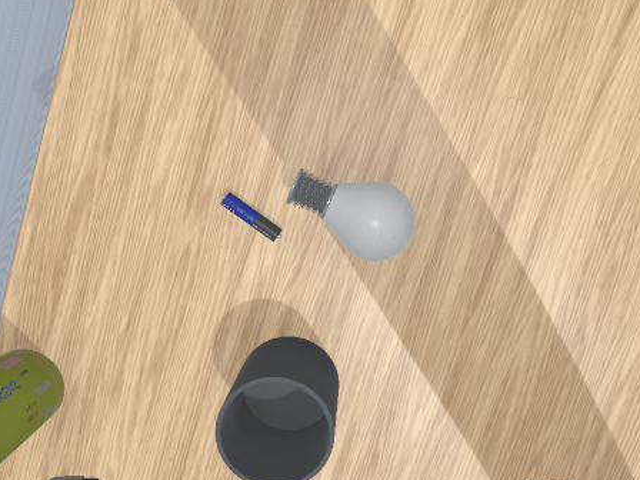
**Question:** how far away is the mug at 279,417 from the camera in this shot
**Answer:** about 468 millimetres

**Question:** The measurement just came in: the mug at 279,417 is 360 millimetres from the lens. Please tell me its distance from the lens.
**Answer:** 360 millimetres

